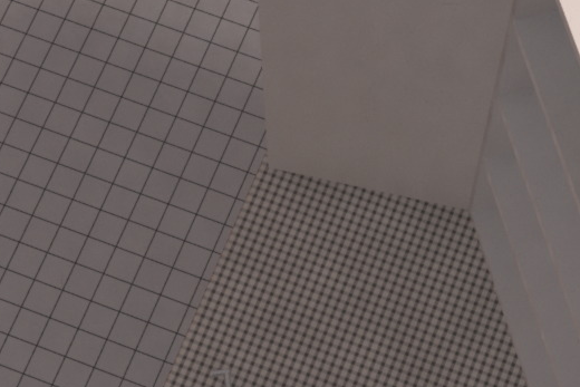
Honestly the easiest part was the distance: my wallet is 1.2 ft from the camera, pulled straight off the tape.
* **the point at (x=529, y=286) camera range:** 5.2 ft
